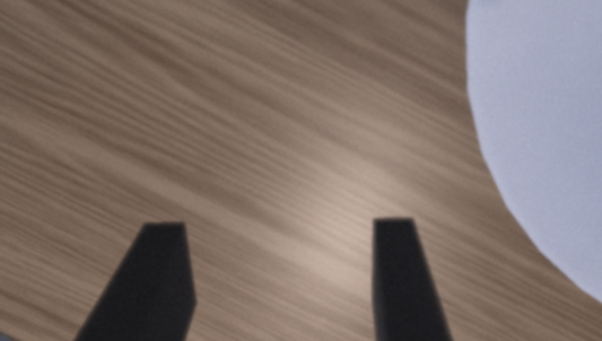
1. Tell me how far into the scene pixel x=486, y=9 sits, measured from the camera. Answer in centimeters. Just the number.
10.9
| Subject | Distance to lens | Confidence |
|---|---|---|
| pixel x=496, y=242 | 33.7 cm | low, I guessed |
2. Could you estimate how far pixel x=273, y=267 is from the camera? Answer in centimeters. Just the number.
21.3
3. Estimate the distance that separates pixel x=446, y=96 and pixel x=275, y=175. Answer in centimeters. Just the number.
6.3
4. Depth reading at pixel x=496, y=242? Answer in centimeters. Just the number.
17.4
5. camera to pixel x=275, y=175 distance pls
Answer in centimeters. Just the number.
18.4
